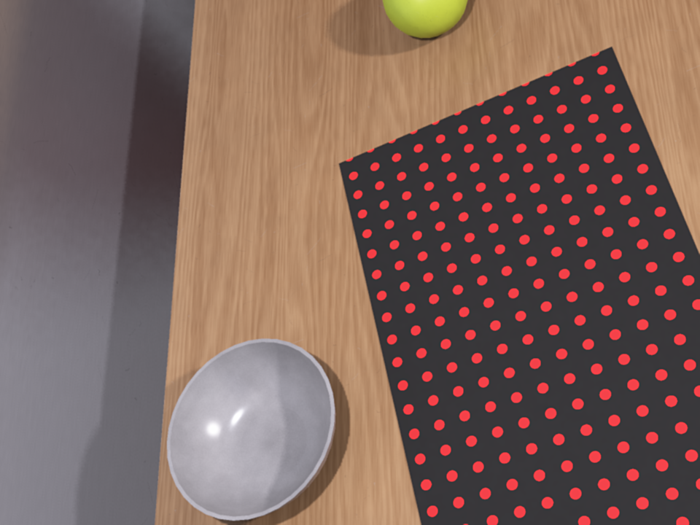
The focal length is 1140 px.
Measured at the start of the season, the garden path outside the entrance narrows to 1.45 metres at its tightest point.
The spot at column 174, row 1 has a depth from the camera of 1.46 metres.
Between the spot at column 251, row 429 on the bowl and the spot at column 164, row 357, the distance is 0.35 metres.
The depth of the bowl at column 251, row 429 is 0.94 metres.
